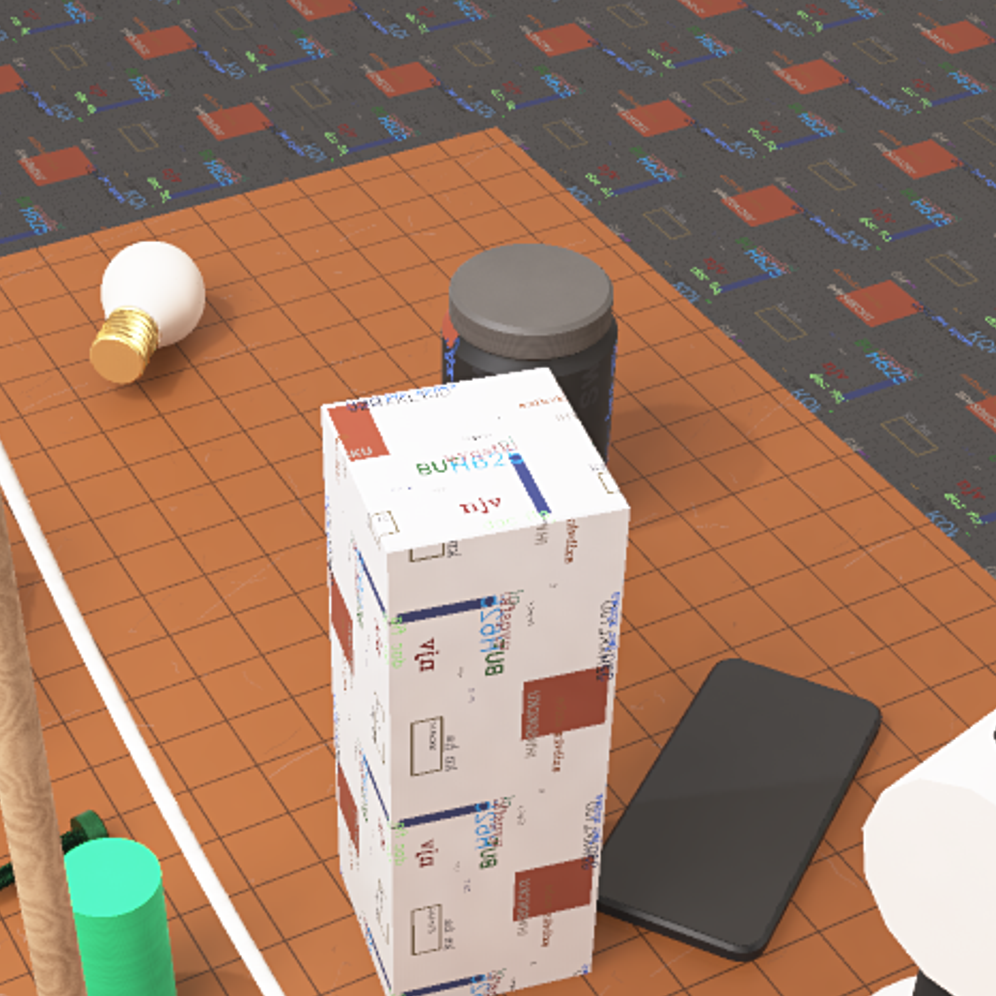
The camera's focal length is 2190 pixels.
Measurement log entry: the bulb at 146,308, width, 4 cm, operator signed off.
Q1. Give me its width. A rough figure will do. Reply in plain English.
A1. The span of the bulb at 146,308 from edge to edge is 4 cm.

